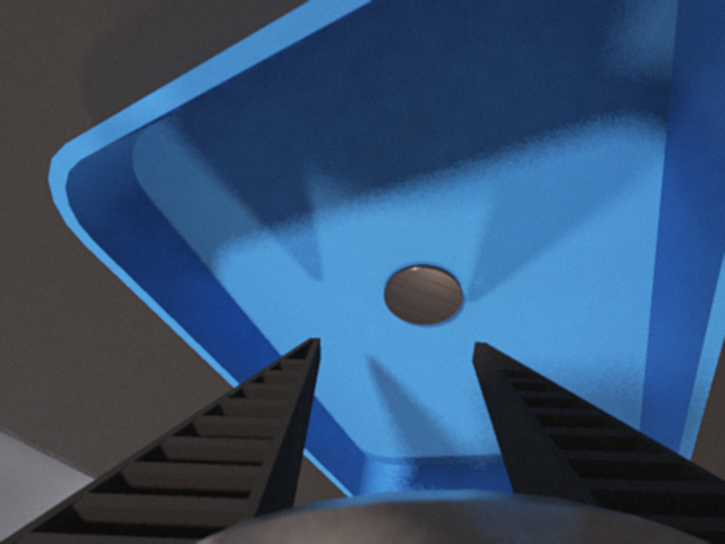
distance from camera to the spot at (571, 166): 7.6 centimeters.
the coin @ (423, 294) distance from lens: 10.3 centimeters.
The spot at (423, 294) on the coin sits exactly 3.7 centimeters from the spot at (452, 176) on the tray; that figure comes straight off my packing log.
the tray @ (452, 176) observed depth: 8.2 centimeters.
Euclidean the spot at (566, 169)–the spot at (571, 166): 0.1 centimeters.
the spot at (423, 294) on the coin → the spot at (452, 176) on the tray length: 3.7 centimeters.
